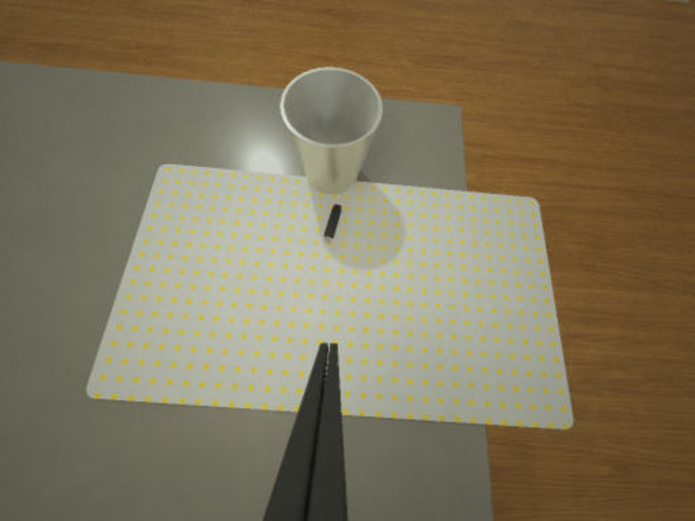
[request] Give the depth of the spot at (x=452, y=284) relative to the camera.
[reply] about 30.1 centimeters
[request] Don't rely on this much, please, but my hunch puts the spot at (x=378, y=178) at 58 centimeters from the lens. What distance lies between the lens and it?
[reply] about 34 centimeters
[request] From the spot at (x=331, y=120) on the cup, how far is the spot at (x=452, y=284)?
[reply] about 22.6 centimeters
